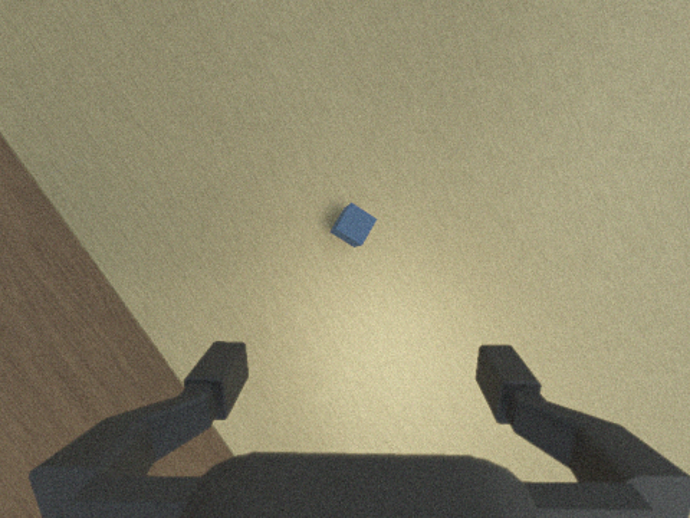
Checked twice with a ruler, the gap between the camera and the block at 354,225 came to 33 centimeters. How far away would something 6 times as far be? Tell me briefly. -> Going by the figure you gave, it's 198 centimeters.
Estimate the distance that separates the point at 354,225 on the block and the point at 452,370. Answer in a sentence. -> Measured in 3D, the distance from the point at 354,225 on the block to the point at 452,370 is 19.6 centimeters.
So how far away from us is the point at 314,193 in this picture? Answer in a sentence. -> The range from the camera to the point at 314,193 is 35.2 centimeters.
